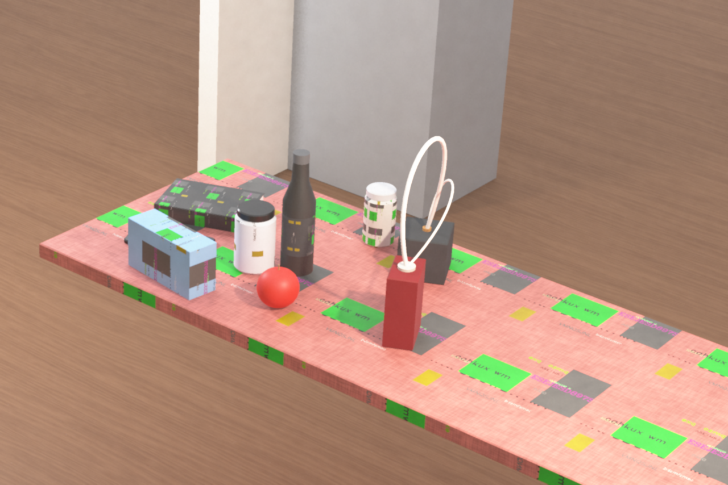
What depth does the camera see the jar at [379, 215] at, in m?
3.3 m
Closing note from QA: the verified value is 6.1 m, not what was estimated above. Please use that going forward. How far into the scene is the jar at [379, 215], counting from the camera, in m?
6.1 m
